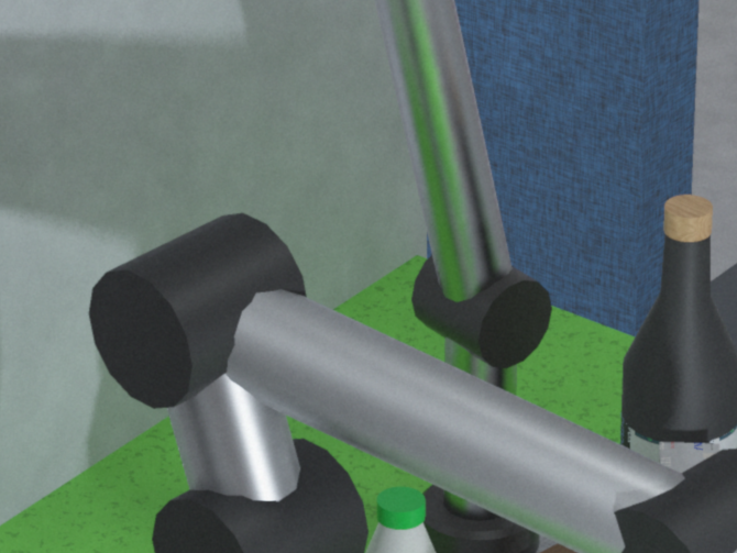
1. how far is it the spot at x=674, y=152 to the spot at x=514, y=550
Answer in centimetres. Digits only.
118
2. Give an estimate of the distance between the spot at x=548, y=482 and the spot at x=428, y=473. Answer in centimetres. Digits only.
7
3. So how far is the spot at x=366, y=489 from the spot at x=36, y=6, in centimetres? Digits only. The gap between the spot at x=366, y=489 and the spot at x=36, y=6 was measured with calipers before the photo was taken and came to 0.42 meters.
42
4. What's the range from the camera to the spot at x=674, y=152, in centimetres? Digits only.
423
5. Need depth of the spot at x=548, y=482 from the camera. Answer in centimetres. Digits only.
273
